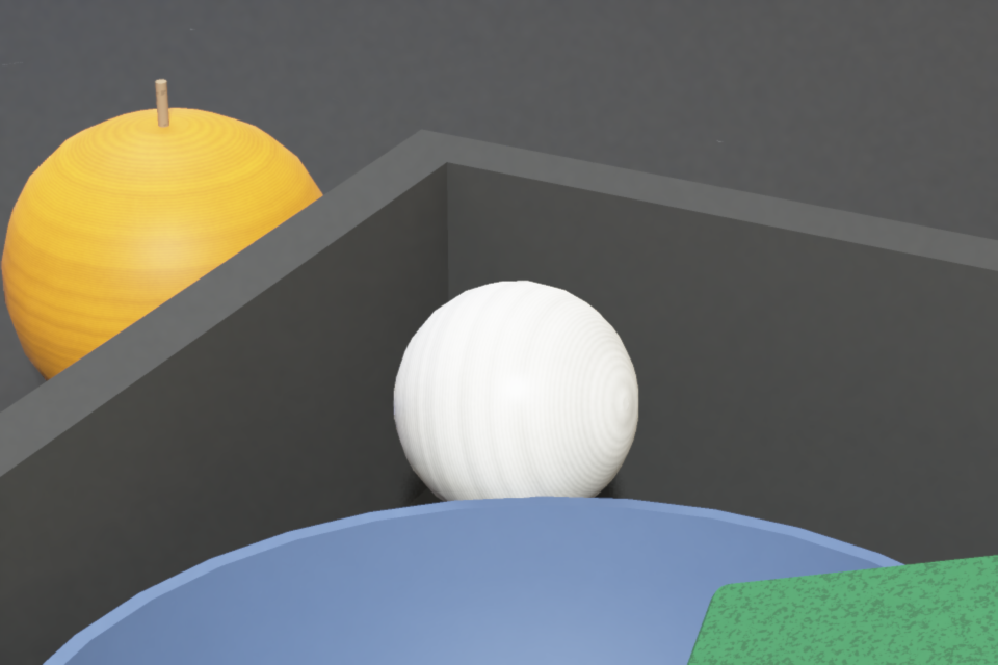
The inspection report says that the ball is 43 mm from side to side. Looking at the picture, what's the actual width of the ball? 43 mm
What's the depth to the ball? 448 mm
